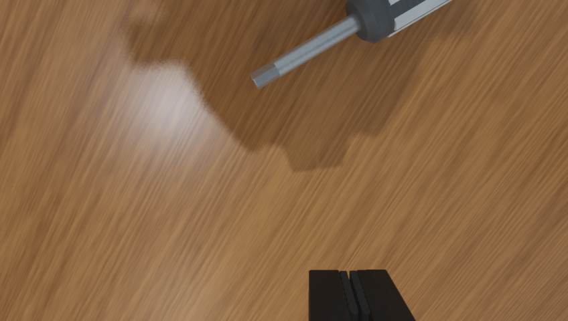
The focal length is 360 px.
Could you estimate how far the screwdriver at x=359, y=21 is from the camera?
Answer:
~13.9 cm
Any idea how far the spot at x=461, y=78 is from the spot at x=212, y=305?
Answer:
~17.1 cm
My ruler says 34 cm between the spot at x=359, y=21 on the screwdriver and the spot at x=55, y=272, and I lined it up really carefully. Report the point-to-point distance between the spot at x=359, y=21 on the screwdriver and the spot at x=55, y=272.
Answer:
34 cm
